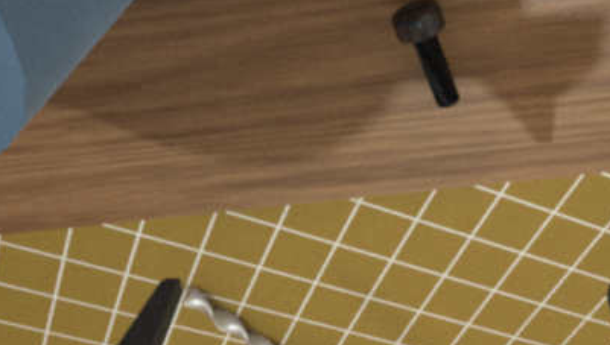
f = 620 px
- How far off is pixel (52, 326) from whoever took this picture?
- About 21.6 cm.
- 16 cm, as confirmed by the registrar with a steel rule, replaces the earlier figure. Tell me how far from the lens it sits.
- 16 cm.
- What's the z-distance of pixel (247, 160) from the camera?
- About 12.4 cm.
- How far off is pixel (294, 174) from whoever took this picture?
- About 12.5 cm.
